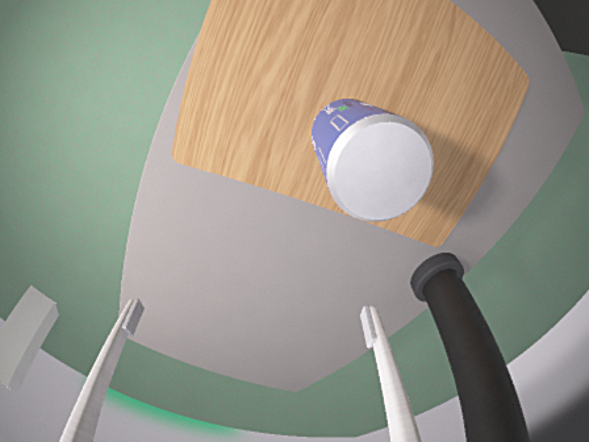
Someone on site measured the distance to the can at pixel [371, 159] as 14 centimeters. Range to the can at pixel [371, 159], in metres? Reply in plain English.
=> The camera is separated from the can at pixel [371, 159] by 0.14 m.
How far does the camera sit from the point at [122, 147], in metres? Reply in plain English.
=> The scene depth at the point at [122, 147] is 0.79 m.
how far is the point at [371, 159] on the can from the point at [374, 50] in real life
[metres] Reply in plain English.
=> A straight line from the point at [371, 159] on the can to the point at [374, 50] would be 0.137 m long.
